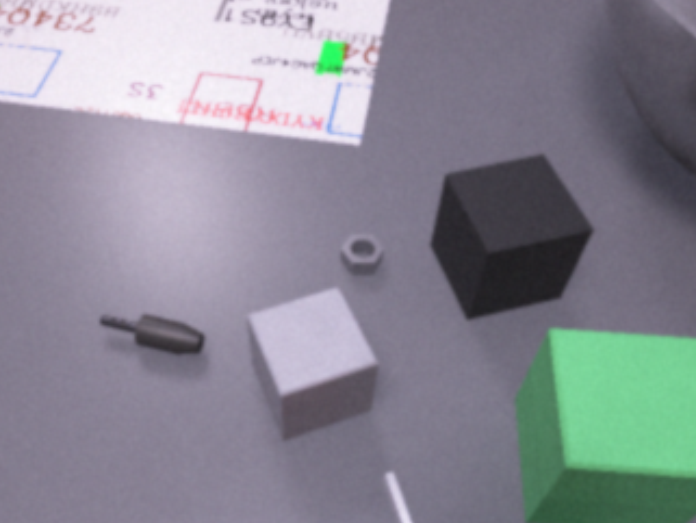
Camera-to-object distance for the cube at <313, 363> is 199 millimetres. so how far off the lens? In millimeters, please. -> 199 millimetres
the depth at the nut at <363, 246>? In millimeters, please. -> Approx. 261 millimetres
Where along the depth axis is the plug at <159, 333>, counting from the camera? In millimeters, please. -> Approx. 225 millimetres
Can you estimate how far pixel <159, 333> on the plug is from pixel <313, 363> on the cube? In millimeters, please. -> Approx. 56 millimetres
